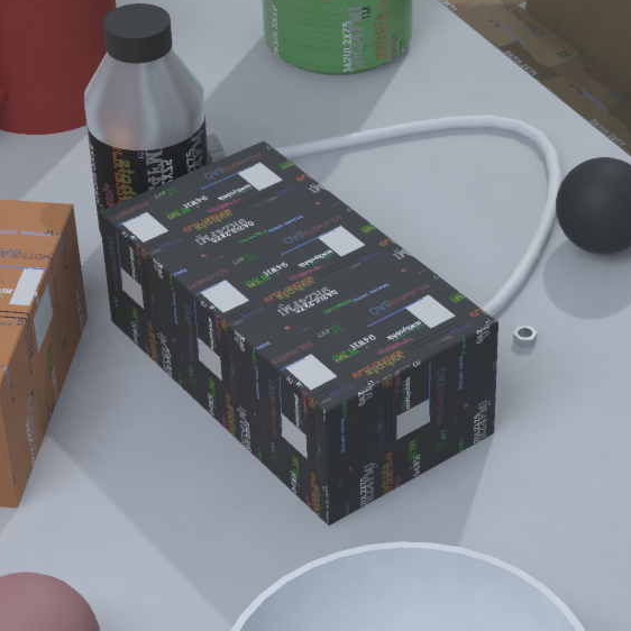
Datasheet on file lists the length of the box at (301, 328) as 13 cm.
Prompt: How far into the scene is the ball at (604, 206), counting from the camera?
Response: 67.5 cm

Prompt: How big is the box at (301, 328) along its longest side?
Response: 13 cm

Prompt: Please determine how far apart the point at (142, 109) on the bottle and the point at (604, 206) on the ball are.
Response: 15.7 cm

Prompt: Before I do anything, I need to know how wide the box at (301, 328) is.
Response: 7.8 cm

